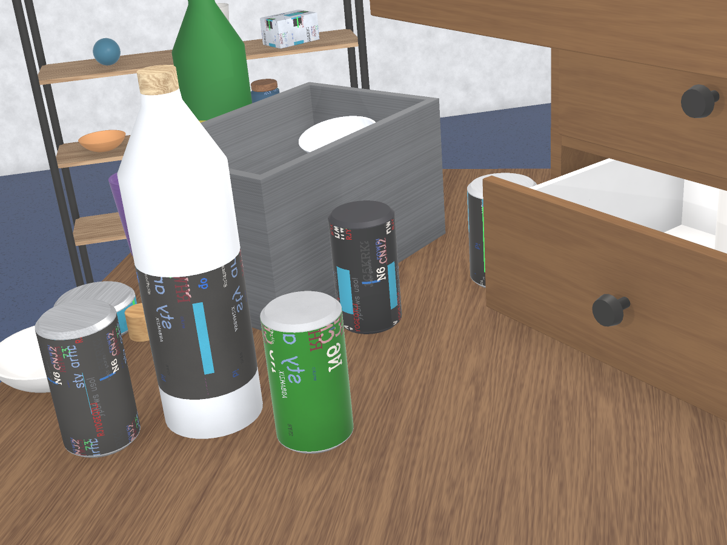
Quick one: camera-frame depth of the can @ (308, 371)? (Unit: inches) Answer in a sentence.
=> In camera coordinates, the can @ (308, 371) has a depth of 30.8 in.
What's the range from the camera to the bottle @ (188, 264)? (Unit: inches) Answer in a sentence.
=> The distance between the lens and the bottle @ (188, 264) is 30.8 in.
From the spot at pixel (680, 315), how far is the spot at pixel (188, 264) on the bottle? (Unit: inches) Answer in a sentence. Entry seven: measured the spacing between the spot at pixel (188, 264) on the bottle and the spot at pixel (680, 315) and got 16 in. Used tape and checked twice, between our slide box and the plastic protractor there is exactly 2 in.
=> Taking depth into account, the spot at pixel (188, 264) on the bottle and the spot at pixel (680, 315) are 16 in apart.
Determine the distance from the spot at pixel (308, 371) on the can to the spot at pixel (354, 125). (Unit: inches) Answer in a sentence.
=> Taking depth into account, the spot at pixel (308, 371) on the can and the spot at pixel (354, 125) are 19.2 in apart.
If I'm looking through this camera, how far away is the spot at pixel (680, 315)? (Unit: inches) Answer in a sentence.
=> Along the camera's viewing axis, the spot at pixel (680, 315) is 32.1 in out.
